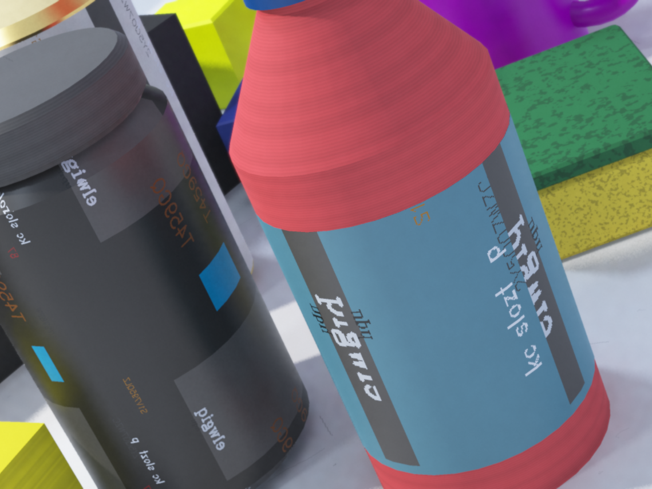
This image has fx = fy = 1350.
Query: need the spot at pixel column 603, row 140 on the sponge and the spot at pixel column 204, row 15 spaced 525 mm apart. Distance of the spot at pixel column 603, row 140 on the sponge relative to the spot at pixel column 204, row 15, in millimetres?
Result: 268
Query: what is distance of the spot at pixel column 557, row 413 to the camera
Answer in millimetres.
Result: 323
